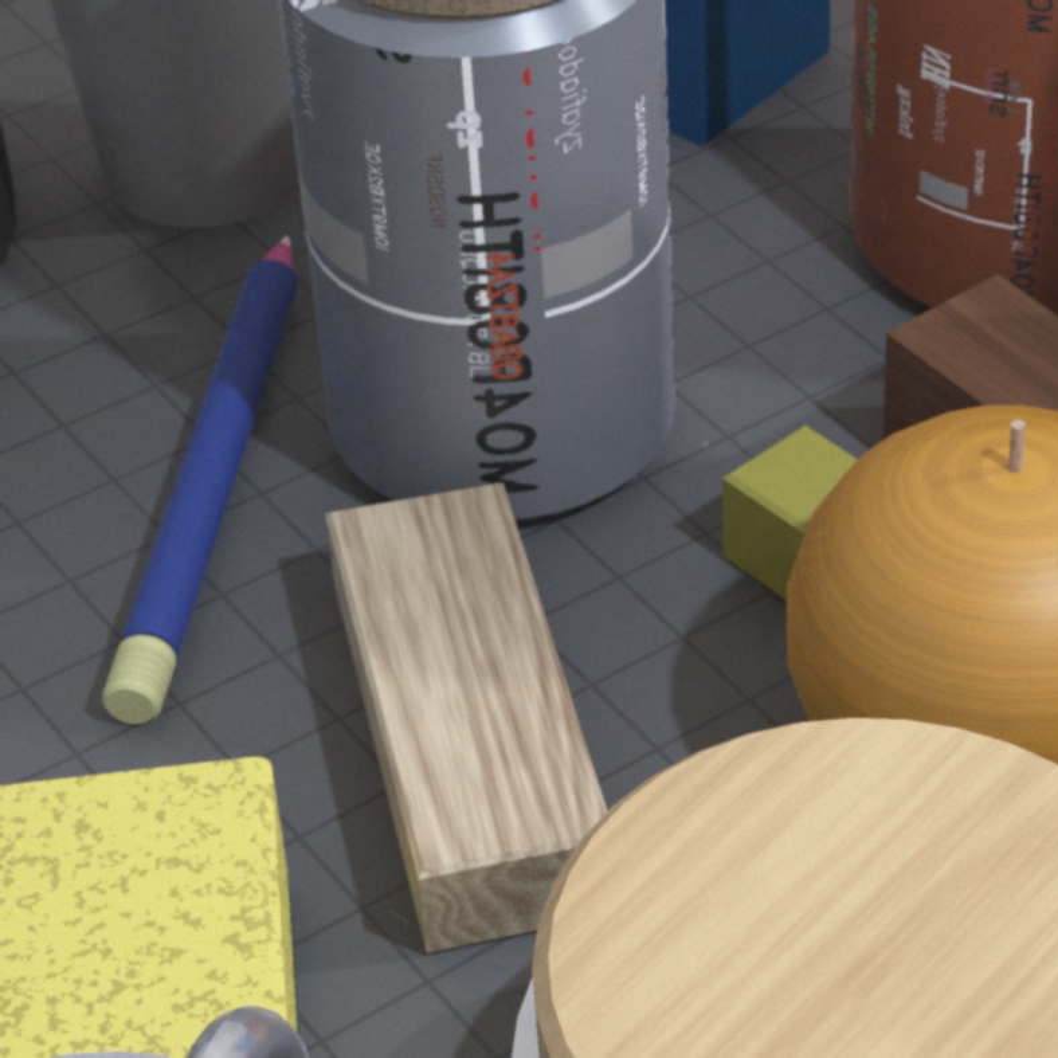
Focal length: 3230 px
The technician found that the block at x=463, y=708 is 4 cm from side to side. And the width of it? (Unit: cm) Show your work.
True span ≈ 4.0 cm (given)
There's nothing to calculate: the width is 4.0 cm.
